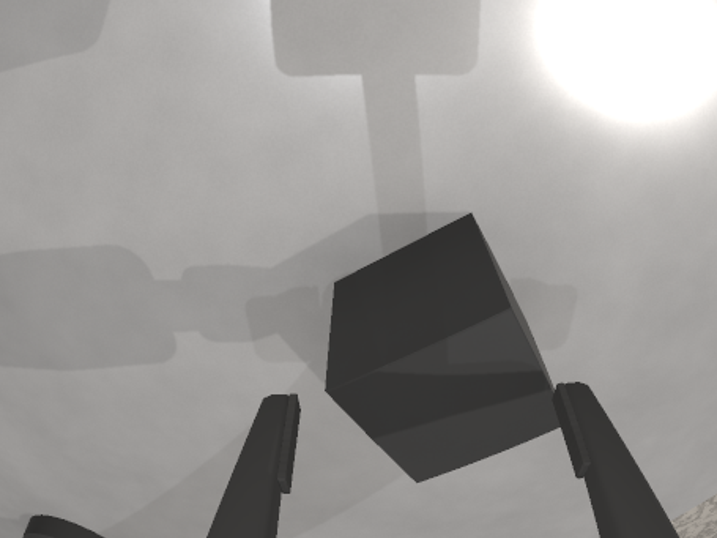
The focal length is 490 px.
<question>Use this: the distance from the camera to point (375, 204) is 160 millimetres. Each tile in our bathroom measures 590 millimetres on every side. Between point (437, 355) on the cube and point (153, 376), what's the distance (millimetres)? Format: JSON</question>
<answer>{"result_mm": 142}</answer>
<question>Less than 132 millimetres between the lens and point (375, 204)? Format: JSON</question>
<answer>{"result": false}</answer>
